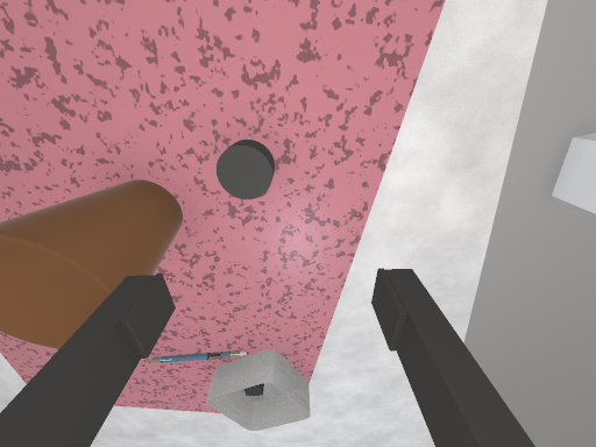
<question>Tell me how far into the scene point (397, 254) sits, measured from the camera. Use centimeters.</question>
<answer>23.5 centimeters</answer>
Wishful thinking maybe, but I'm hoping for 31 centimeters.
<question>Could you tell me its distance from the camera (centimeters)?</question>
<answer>23.5 centimeters</answer>
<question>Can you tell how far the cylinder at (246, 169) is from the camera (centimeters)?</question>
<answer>16.7 centimeters</answer>
